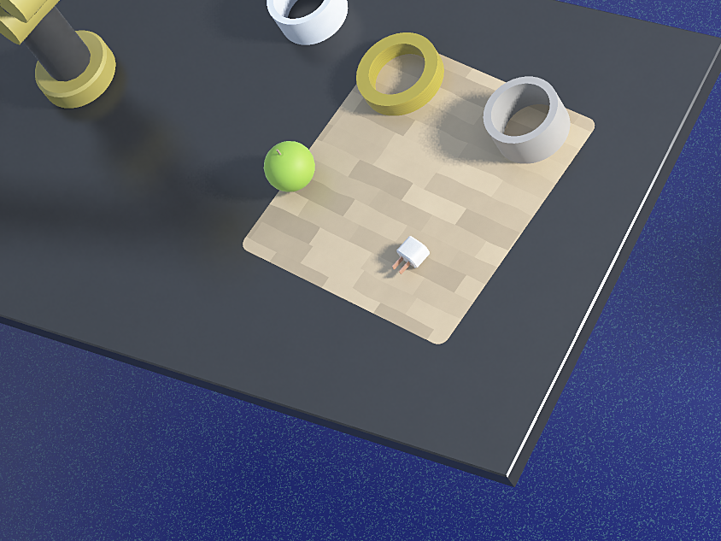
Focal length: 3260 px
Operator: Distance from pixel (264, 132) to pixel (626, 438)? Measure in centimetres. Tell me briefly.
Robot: approx 83 cm
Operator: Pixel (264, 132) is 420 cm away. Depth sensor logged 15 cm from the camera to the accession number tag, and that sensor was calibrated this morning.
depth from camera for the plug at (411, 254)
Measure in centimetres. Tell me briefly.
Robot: The depth is 399 cm.
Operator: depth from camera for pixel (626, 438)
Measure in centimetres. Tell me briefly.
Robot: 471 cm from the camera.
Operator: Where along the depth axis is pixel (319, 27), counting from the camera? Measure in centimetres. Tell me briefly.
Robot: Depth: 422 cm.
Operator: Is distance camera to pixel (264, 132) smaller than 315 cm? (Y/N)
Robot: N.
